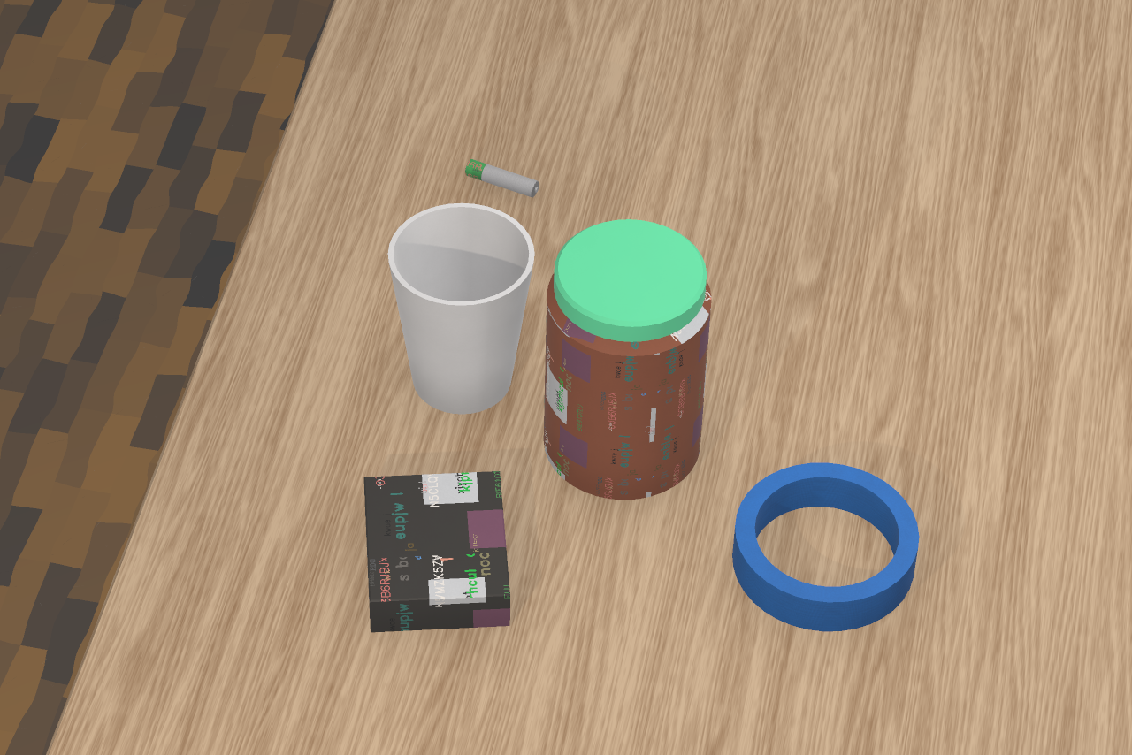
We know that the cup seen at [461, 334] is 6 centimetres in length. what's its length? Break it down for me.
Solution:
Real span = 6.0 cm, as given
So the length is 6.0 cm.
